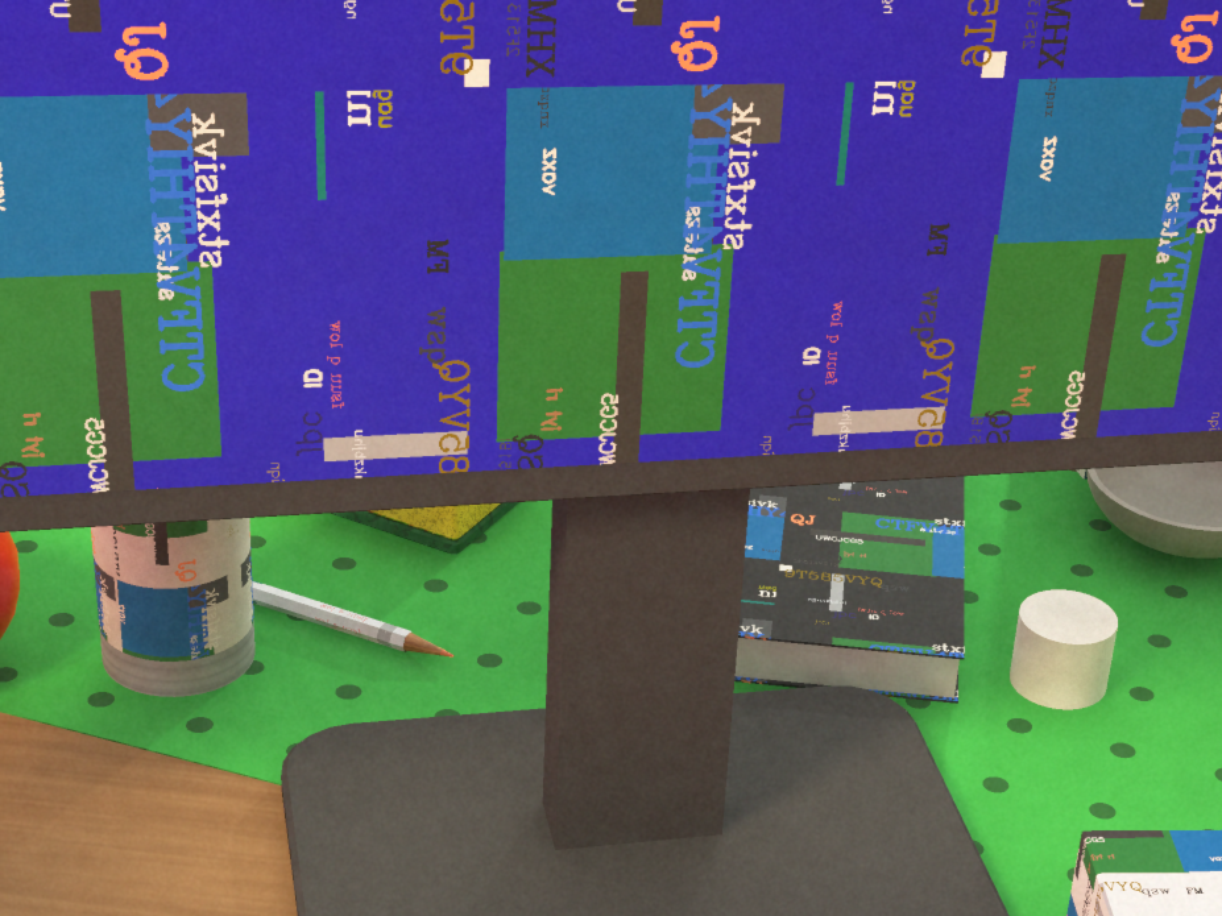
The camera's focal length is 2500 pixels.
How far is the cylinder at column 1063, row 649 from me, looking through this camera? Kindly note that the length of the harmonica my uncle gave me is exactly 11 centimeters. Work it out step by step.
Physical span ~ 3.5 cm
Opposite edges: (1015, 642), (1112, 657)
Apparent span = sqrt((1112 - 1015)**2 + (657 - 642)**2) = 98 px
Distance from the camera = focal length * physical span / apparent span = 2500 * 3.5 / 98 = 89.3 cm
